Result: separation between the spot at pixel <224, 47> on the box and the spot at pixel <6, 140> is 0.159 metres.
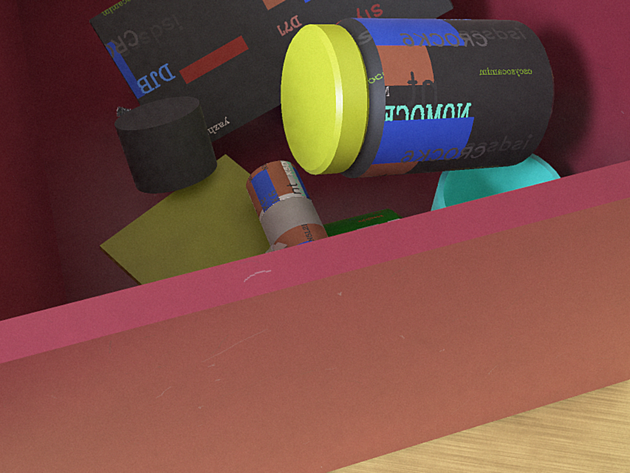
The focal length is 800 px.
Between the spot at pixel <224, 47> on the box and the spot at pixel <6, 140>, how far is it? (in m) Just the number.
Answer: 0.159
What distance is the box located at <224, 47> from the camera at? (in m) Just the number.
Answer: 0.553
